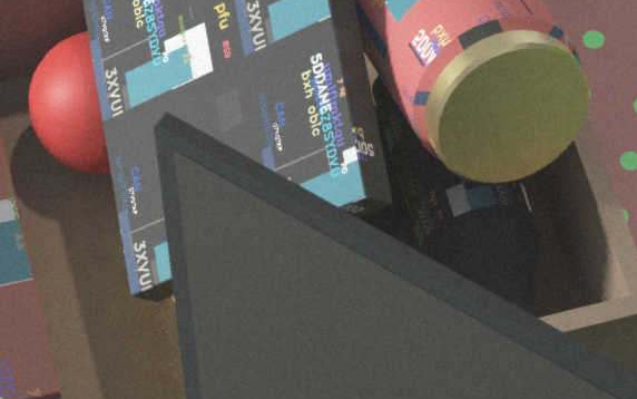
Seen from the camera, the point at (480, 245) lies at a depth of 1.73 metres.
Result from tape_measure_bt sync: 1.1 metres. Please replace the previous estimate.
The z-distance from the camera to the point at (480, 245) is 1.1 metres.
